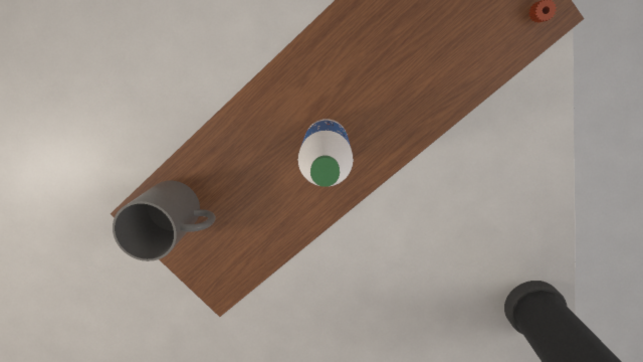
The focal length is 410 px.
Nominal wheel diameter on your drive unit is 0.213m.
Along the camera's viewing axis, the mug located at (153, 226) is 0.627m out.
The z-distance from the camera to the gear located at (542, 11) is 0.535m.
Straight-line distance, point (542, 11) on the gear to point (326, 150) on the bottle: 0.349m.
